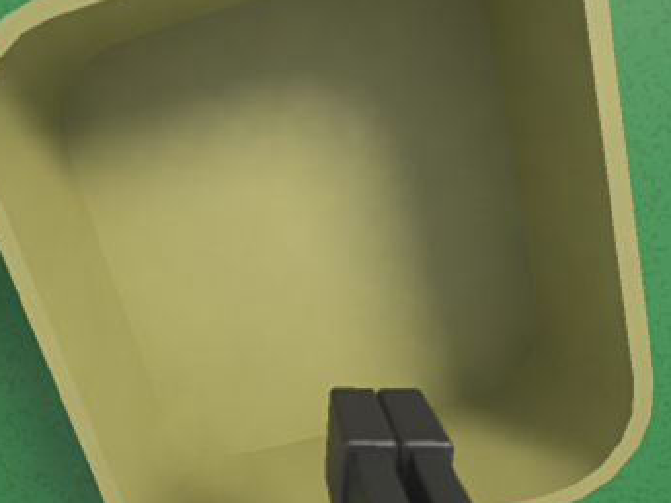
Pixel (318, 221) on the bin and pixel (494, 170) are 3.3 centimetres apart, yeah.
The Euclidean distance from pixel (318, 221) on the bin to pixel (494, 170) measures 3.3 centimetres.
